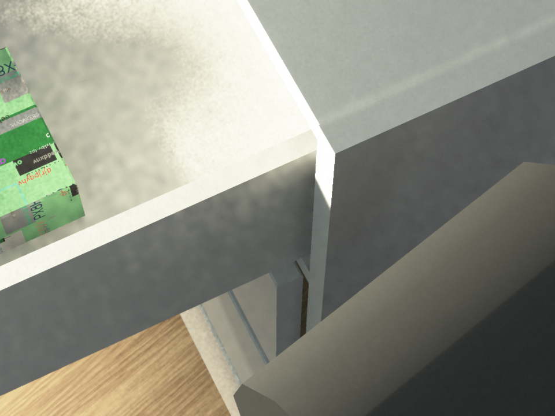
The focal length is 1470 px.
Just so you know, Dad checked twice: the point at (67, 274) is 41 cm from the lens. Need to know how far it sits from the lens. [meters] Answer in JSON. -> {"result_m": 0.41}
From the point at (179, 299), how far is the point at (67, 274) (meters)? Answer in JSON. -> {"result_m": 0.062}
